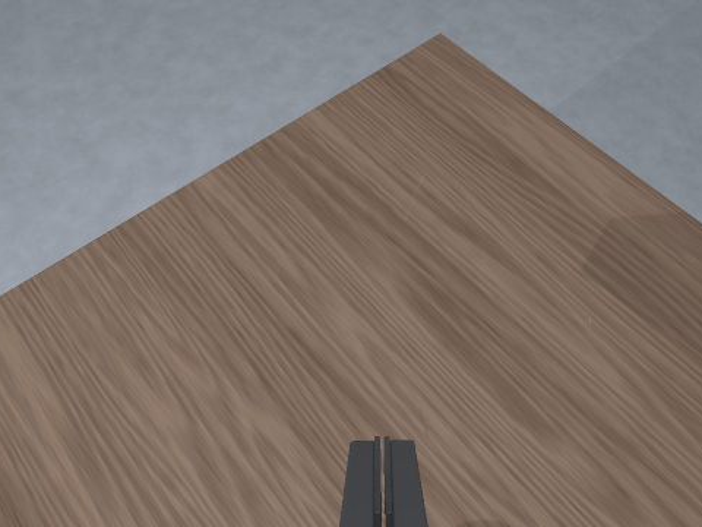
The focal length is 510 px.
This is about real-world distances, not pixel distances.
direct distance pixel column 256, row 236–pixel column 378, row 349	6.8 cm
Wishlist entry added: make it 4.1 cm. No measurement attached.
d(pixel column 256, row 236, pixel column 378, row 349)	6.8 cm
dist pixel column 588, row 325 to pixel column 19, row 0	206.8 cm
